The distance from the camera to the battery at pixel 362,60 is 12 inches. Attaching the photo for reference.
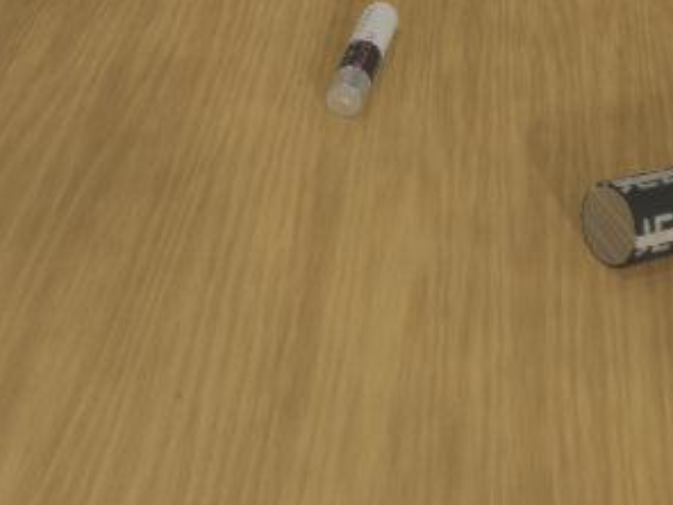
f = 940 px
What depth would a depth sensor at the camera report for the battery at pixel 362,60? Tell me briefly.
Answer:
It's 12 inches away.
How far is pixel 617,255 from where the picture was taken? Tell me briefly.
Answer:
10.4 inches from the camera.
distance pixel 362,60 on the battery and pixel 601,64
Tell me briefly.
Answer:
3.5 inches
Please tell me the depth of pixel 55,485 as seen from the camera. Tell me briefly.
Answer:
The depth is 8 inches.
